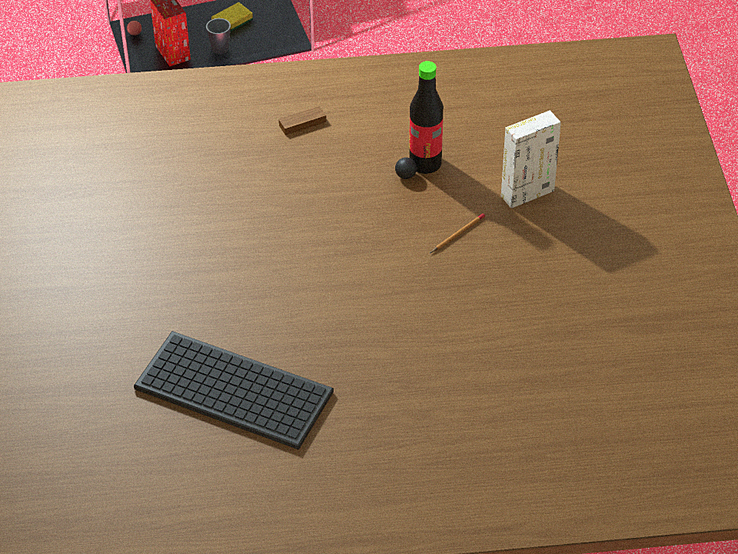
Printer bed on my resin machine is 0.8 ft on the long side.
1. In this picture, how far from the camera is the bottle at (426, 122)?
Around 10.4 ft.
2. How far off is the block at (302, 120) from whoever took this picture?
Around 11 ft.
